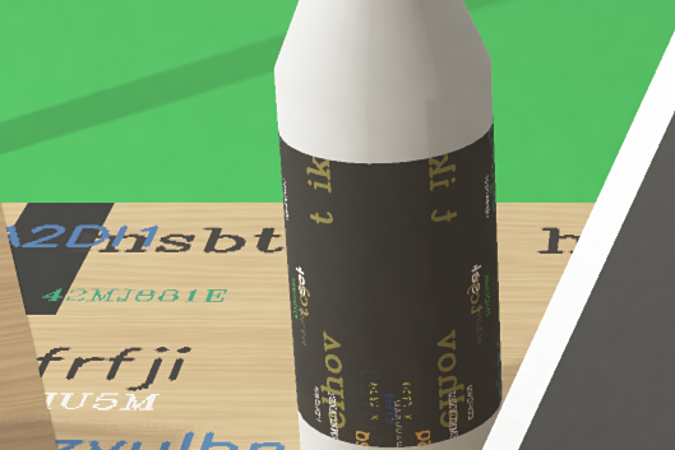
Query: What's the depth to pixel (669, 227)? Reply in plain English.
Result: It's 422mm away.
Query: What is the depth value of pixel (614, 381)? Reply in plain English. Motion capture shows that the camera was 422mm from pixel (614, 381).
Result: It's 422mm.
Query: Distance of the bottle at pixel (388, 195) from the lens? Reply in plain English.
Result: 543mm.
